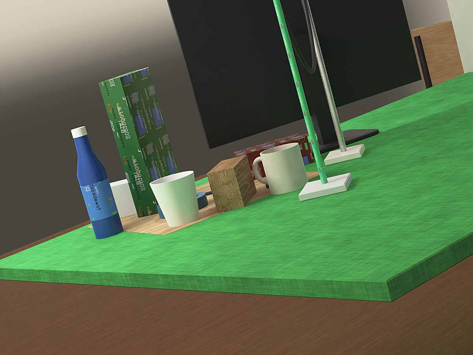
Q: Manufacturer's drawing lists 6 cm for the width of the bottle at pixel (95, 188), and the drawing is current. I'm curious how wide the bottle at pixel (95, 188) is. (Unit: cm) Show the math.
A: Actual span = 6.0 cm (as stated)
There's nothing to calculate: the width is 6.0 cm.
